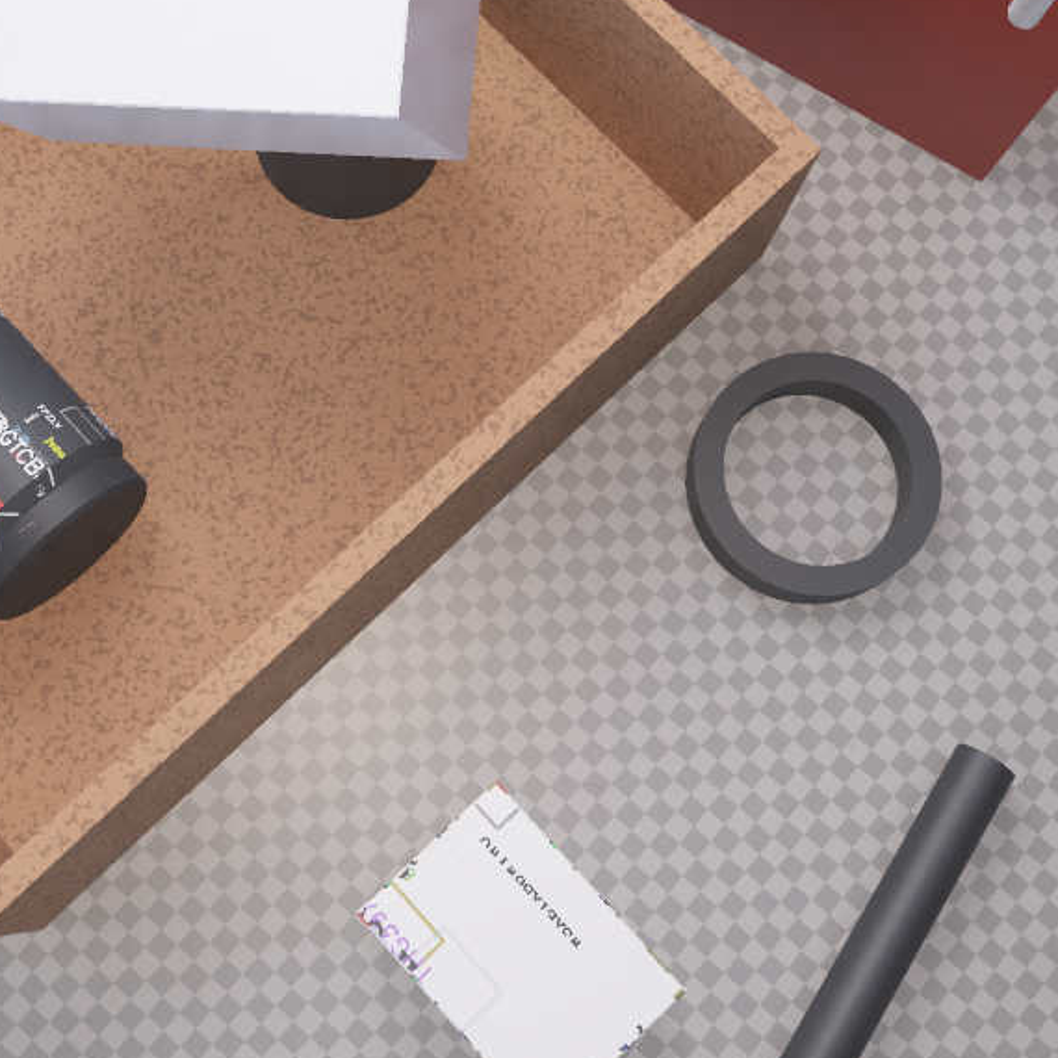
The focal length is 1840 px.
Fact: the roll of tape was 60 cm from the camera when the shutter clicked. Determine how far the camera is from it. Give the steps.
Distance = 60.0 cm (given)
Answer: 60.0 cm
